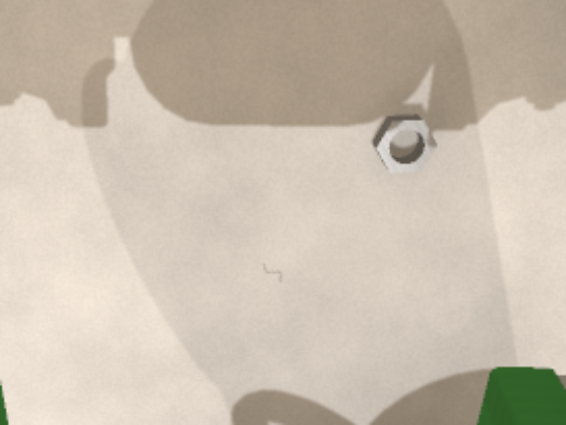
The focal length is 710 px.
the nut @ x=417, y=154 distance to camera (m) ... 0.18
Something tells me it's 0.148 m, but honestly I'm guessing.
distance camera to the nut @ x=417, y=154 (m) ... 0.18
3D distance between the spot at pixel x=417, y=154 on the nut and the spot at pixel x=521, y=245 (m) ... 0.041
